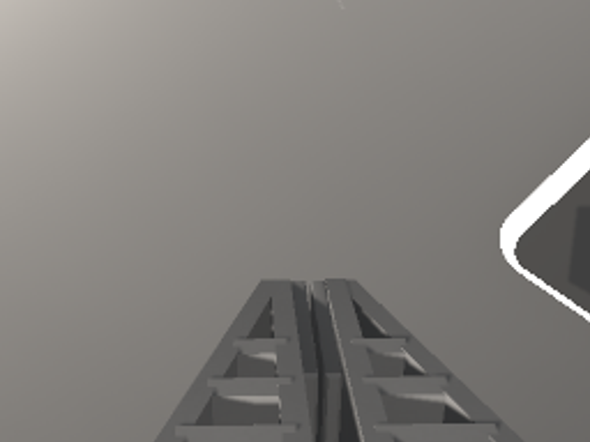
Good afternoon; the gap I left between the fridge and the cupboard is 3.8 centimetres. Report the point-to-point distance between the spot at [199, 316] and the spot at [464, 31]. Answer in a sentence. The distance from the spot at [199, 316] to the spot at [464, 31] is 10.9 centimetres.
